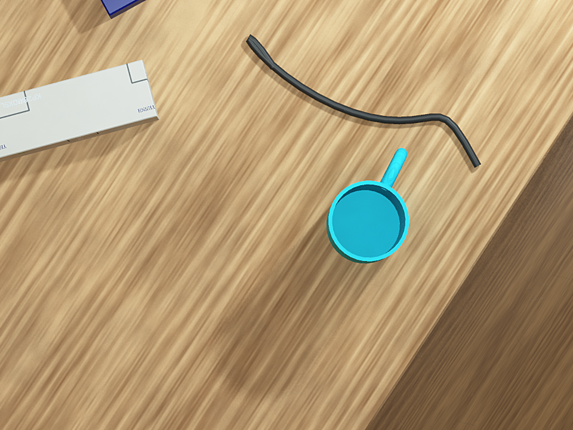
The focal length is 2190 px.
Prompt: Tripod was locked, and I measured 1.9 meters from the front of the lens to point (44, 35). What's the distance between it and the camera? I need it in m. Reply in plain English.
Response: I'll go with the given 1.9 meters.

